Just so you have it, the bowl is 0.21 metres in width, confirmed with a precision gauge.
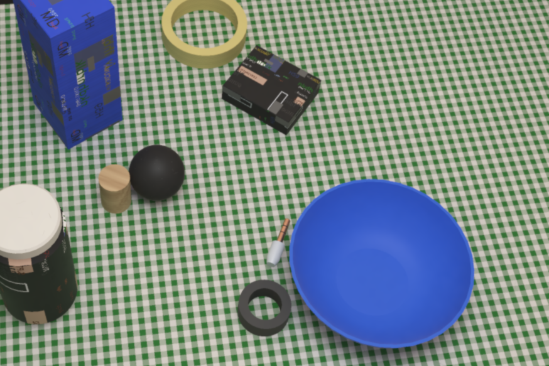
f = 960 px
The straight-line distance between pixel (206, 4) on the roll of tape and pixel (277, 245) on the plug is 0.391 metres.
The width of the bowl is 0.21 metres.
